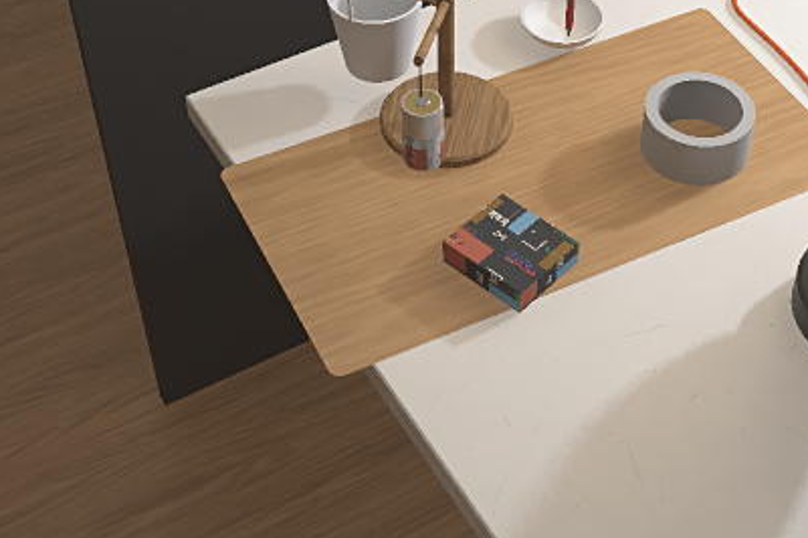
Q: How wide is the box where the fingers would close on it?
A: Maybe 8.9 centimetres.
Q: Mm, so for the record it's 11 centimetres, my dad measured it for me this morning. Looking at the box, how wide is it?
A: It's 11 centimetres.
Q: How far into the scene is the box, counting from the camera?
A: Depth: 152 centimetres.
